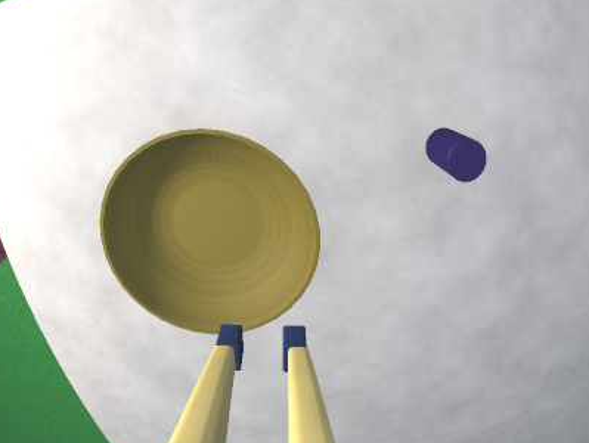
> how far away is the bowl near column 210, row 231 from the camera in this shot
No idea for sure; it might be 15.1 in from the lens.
I'd estimate 11.7 in.
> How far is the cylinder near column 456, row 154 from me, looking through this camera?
Approximately 9.2 in.
